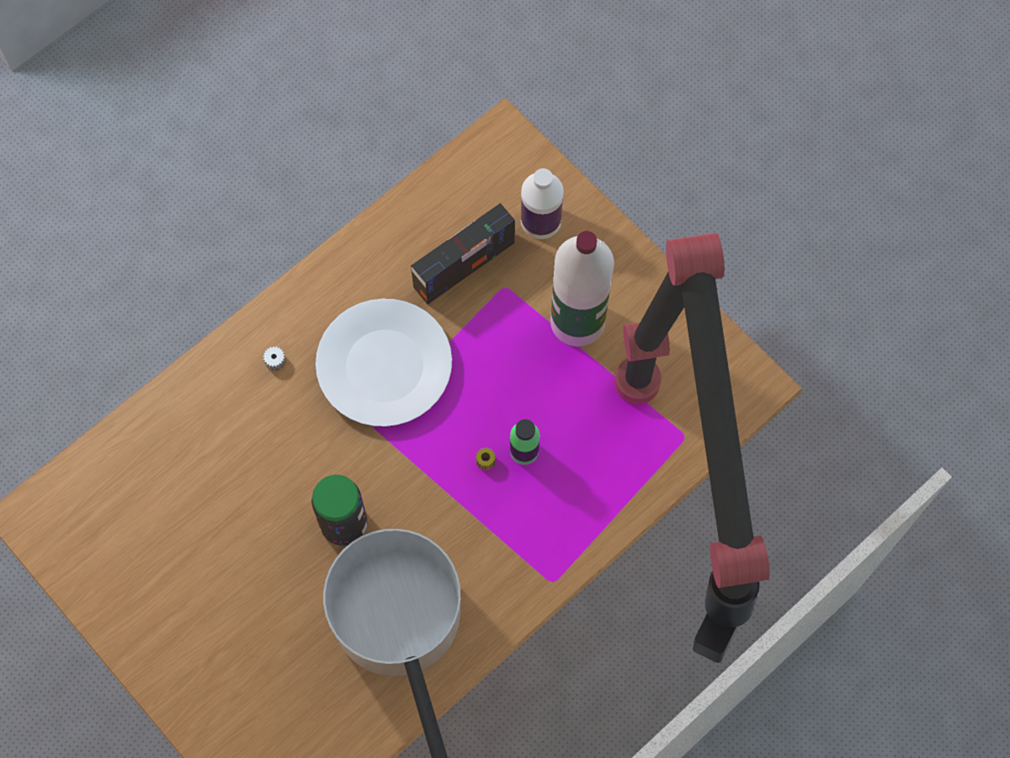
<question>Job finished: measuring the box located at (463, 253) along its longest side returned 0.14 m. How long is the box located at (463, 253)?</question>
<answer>0.14 m</answer>
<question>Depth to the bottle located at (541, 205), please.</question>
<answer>~2.01 m</answer>
